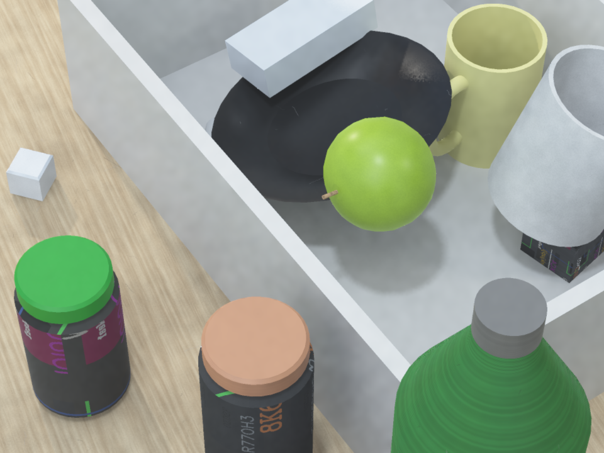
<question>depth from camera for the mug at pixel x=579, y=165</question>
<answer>Approximately 0.973 meters</answer>
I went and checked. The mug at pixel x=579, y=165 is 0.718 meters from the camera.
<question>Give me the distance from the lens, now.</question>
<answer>0.718 meters</answer>
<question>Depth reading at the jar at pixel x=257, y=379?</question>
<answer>Approximately 0.628 meters</answer>
